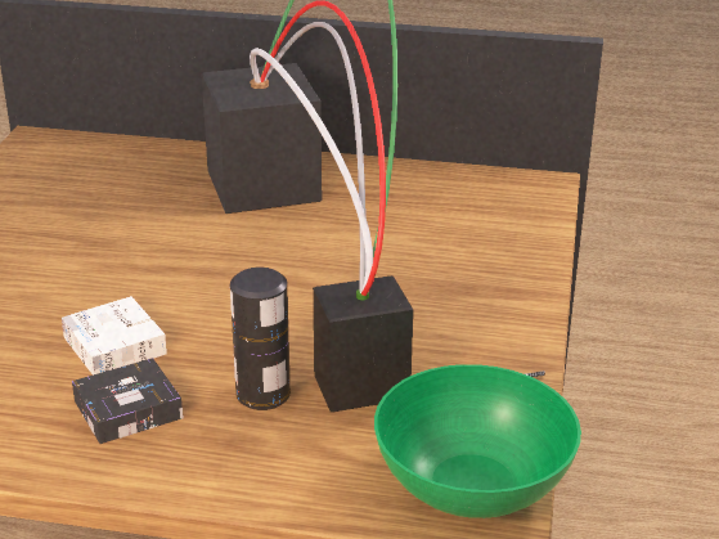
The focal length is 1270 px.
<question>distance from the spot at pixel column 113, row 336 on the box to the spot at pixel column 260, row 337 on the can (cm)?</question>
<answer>19.1</answer>
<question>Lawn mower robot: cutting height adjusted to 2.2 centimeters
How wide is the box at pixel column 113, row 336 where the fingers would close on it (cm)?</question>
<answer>8.7</answer>
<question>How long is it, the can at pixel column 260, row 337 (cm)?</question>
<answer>13.9</answer>
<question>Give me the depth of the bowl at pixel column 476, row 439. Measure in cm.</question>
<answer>117.1</answer>
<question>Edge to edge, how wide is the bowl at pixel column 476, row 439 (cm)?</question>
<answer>17.4</answer>
